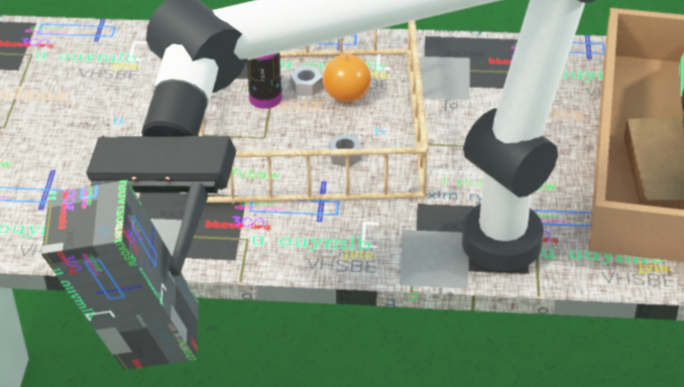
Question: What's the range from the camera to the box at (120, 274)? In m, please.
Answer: About 1.22 m.

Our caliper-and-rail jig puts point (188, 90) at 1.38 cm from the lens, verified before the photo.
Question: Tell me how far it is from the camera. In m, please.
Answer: It looks closer to 1.38 m, so I'd double-check that 1.38 cm.

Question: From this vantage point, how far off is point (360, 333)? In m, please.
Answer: About 2.67 m.

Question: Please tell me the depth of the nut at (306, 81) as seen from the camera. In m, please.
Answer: About 1.92 m.

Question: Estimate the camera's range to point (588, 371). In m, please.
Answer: About 2.6 m.

